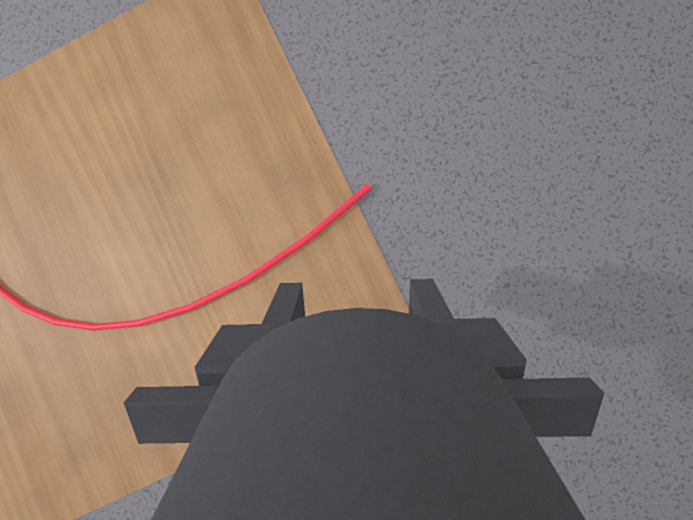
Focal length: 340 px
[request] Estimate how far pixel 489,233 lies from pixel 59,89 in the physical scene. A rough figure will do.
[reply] approx 30 centimeters
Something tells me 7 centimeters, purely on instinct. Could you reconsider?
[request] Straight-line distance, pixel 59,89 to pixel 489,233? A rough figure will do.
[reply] The distance is about 30 centimeters.
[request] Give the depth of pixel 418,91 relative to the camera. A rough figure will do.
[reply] 21 centimeters.
